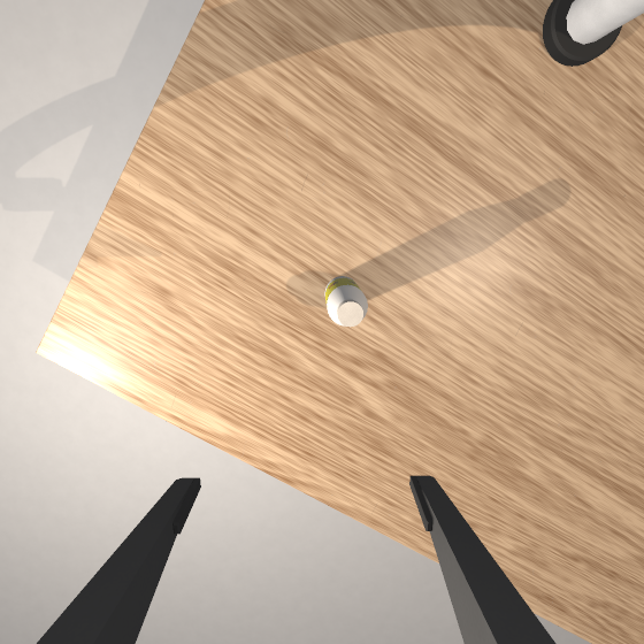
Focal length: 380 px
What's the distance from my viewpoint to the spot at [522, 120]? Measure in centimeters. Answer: 50
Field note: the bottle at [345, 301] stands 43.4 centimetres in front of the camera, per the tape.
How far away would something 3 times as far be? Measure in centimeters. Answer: 130.2
